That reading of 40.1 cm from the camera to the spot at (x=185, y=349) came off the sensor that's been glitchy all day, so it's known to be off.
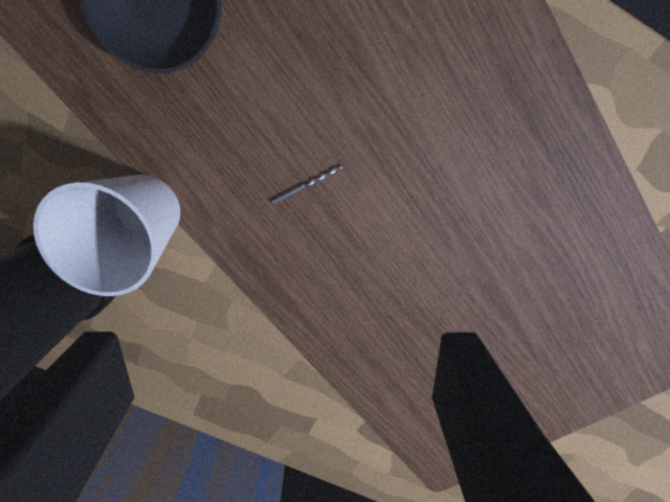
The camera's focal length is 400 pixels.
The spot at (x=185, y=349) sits 40.3 cm from the camera.
